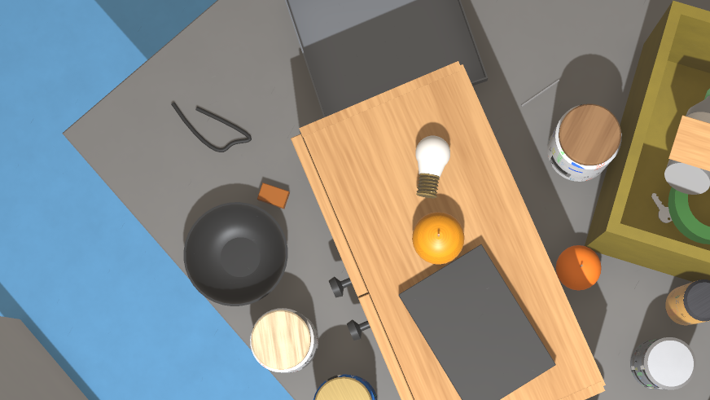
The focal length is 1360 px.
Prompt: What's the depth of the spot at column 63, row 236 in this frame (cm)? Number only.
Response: 265

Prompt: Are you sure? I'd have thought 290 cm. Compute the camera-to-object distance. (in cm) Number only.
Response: 265

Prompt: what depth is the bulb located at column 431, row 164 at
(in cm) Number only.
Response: 163

